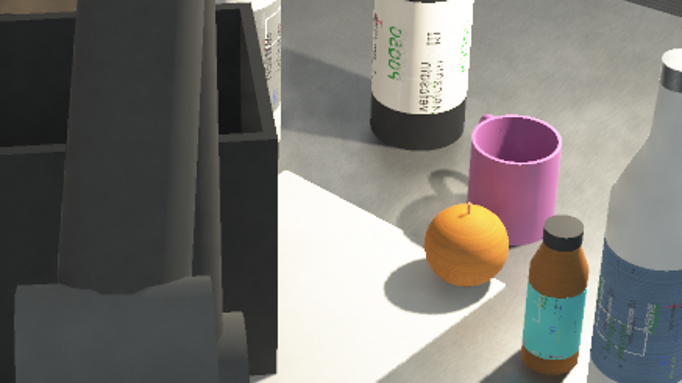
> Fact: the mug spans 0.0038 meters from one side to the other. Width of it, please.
About 0.07 meters, going by the photo. Is 0.0038 meters a typo?
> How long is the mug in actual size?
0.11 meters
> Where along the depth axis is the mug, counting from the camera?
1.59 meters
